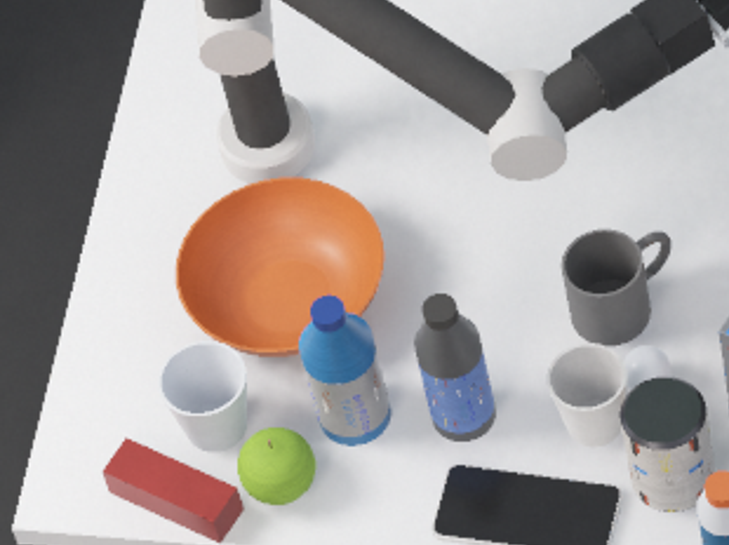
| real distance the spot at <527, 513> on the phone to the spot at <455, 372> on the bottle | 0.14 m |
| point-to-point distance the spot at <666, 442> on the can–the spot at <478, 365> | 0.19 m |
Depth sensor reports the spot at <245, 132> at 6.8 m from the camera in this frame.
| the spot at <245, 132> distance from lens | 6.8 m |
